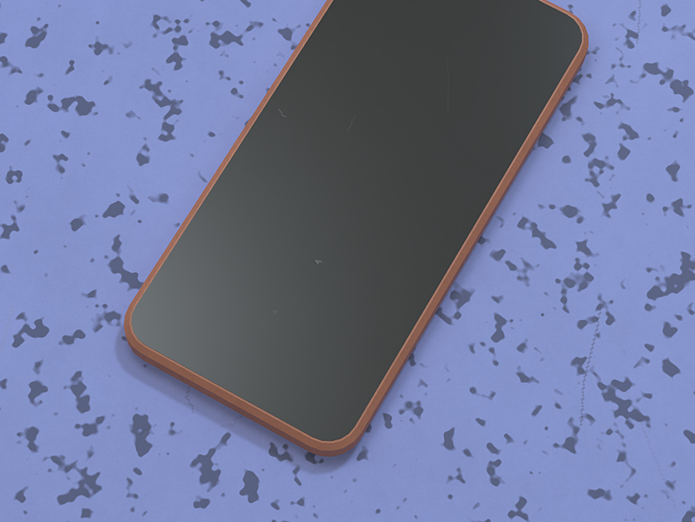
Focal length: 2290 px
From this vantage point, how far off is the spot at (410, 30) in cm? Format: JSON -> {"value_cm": 61.7}
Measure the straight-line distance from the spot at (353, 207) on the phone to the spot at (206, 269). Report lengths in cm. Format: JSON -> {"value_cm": 4.2}
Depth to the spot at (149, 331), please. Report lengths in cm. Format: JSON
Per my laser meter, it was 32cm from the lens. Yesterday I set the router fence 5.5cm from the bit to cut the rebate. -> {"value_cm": 32}
